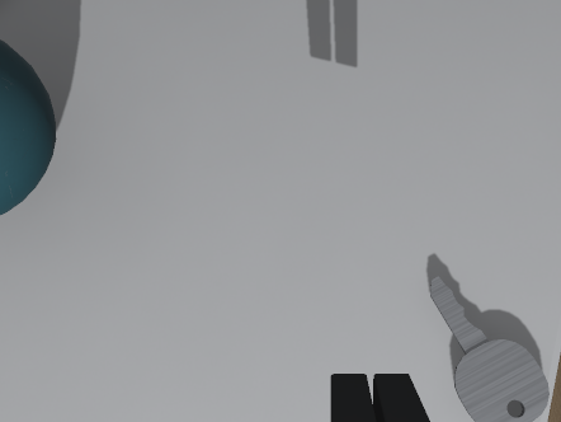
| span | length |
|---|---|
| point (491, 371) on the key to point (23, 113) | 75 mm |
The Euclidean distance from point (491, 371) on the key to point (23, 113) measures 75 mm.
